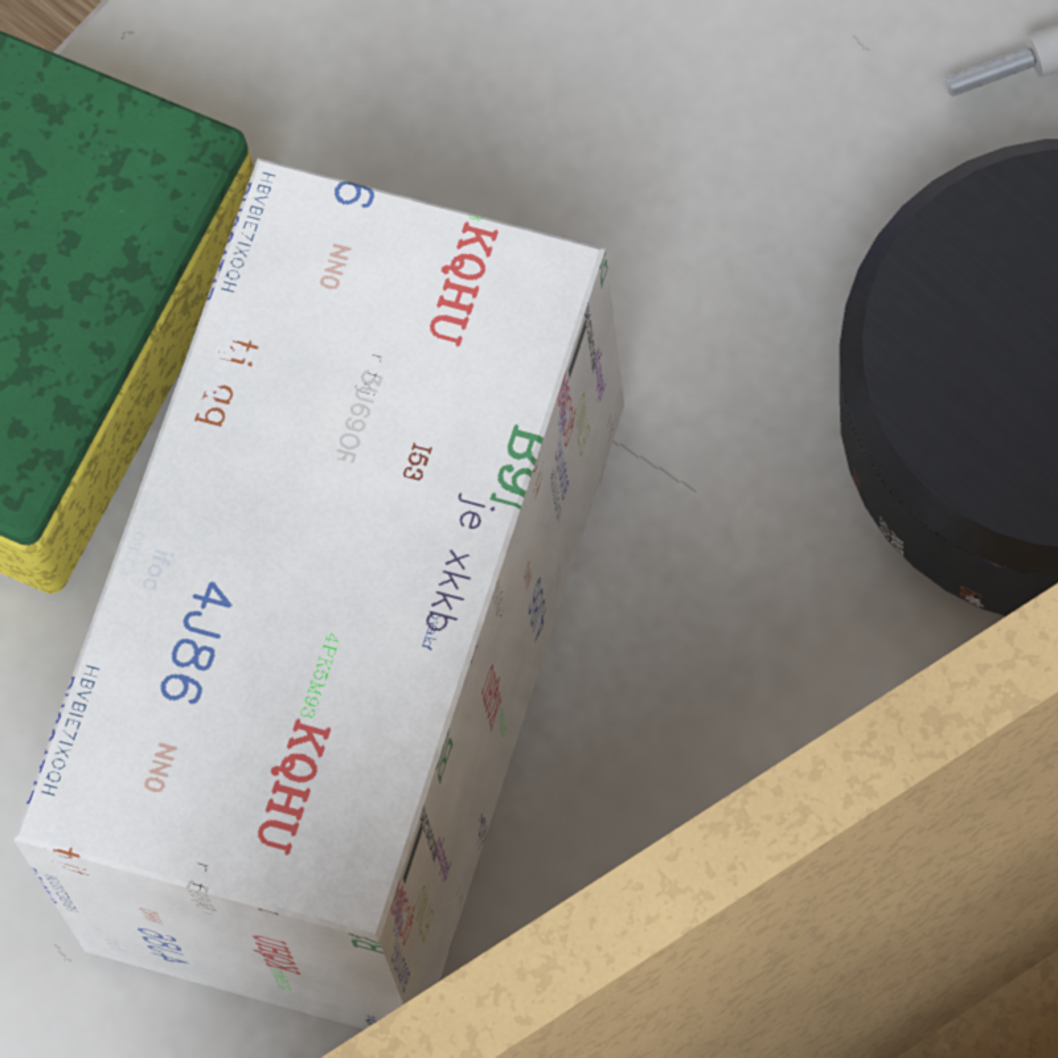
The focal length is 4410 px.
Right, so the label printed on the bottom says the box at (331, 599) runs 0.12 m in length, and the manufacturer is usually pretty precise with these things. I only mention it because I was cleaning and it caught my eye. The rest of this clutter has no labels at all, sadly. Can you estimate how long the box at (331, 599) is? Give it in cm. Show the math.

Actual size ≈ 12.0 cm (your figure)
So the length is 12.0 cm.
